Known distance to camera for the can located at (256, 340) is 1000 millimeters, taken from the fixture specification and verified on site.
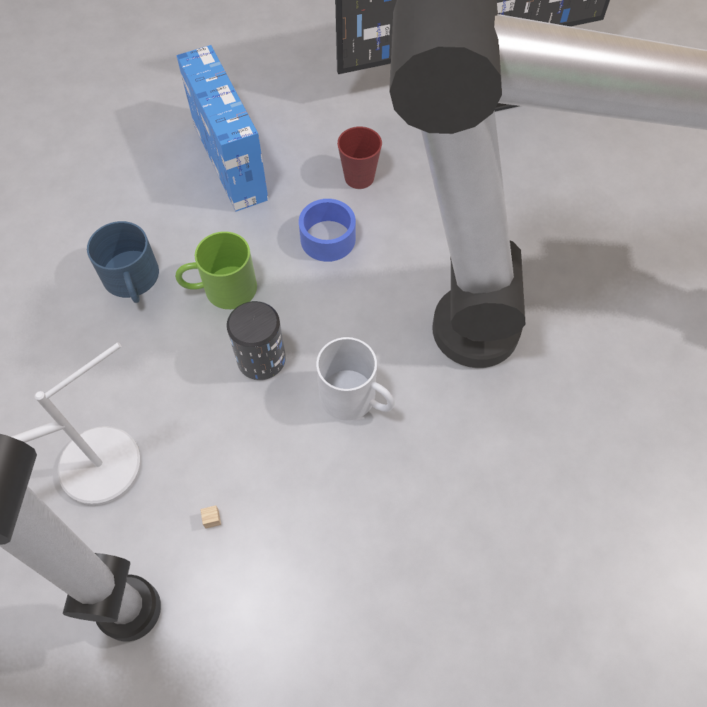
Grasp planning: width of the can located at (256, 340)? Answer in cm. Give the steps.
Distance = 100.0 cm (given)
Opposite edges: (231, 344), (281, 336)
Span in the image = sqrt((281 - 231)^2 + (344 - 336)^2) = 51 px
Focal length ≈ 740 px
Real span = distance * span in the image / focal length = 100.0 * 51 / 740 = 6.9 cm
